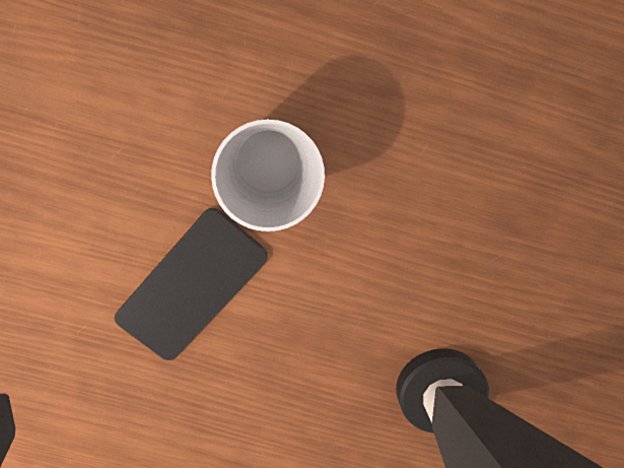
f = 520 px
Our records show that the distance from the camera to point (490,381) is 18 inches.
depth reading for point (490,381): 18 inches
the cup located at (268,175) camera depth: 15.2 inches
